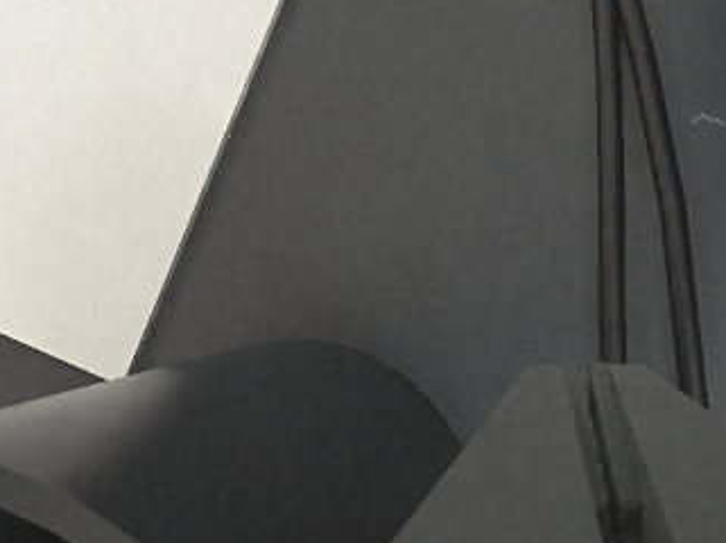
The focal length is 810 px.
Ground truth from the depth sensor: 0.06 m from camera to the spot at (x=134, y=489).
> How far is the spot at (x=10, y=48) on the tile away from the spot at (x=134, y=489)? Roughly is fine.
0.1 m
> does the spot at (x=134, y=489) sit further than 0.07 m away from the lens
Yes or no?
No
